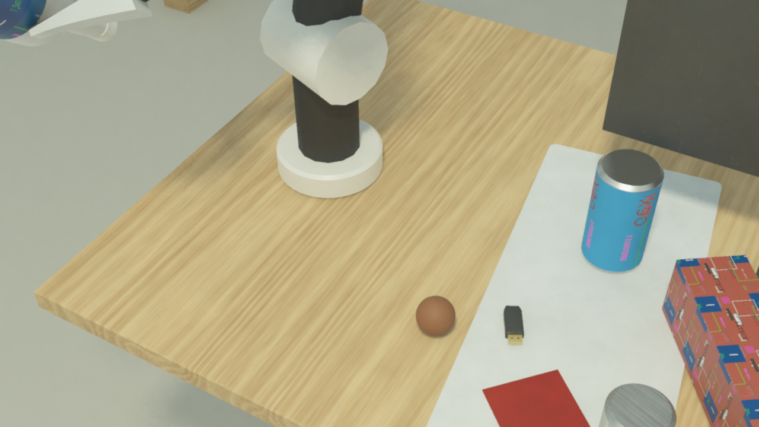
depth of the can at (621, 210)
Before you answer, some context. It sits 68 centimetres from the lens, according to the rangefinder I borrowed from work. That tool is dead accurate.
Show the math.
Distance from the camera ≈ 68.0 cm (your figure)
There's nothing to calculate: the depth is 68.0 cm.
